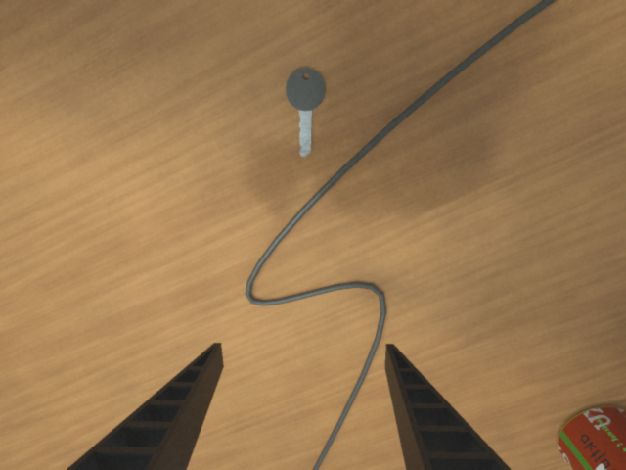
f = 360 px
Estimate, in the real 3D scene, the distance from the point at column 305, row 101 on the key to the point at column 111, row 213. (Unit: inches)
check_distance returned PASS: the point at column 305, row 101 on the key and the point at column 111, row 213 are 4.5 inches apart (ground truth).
4.5 inches
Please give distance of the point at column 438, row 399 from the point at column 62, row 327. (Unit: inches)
8.4 inches
